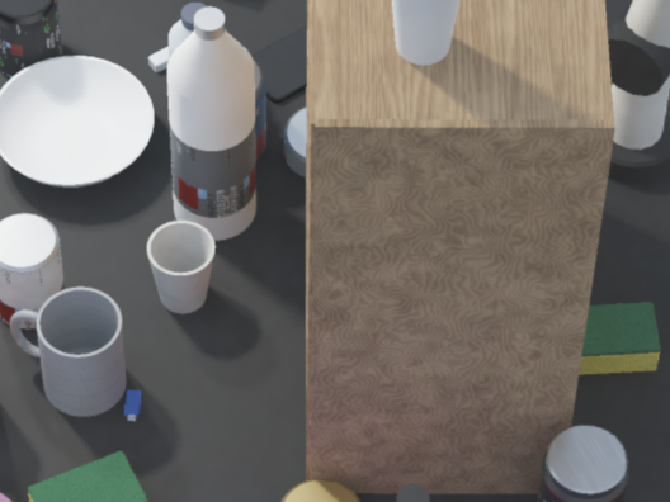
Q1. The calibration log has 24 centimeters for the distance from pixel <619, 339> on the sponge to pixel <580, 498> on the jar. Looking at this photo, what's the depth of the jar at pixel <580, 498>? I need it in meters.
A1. 2.45 m

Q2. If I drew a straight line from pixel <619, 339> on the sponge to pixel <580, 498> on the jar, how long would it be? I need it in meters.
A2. 0.24 m

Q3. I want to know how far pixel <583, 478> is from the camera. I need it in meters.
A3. 2.45 m

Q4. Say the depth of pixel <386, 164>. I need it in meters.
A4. 2.21 m

